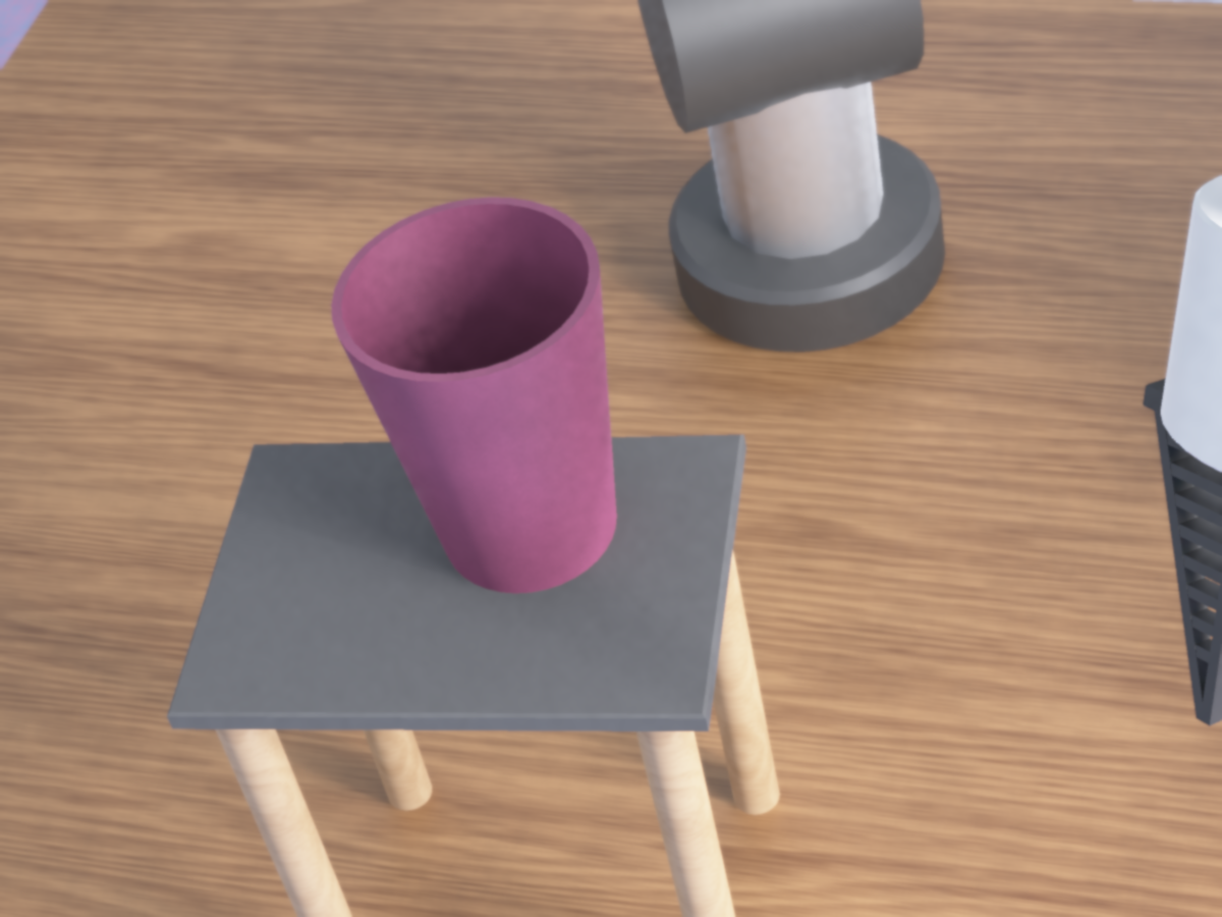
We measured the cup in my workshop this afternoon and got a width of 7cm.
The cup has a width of 7cm.
